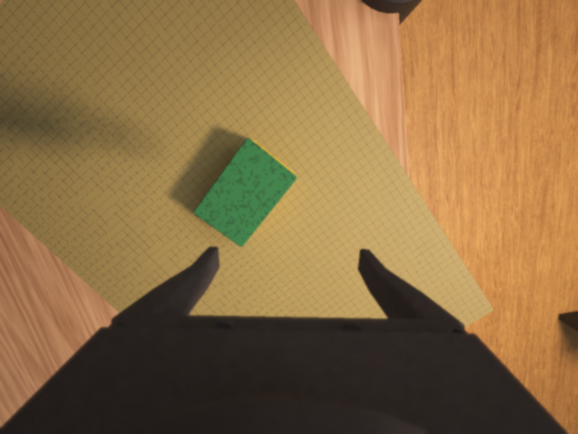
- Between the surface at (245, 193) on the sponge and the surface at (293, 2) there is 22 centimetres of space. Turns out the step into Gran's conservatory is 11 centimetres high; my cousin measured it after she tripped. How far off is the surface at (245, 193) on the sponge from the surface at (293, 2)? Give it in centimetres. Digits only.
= 22
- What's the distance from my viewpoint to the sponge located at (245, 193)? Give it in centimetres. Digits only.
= 29.1
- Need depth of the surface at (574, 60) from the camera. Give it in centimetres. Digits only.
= 120.3
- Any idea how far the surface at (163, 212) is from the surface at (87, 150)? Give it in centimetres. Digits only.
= 11.7
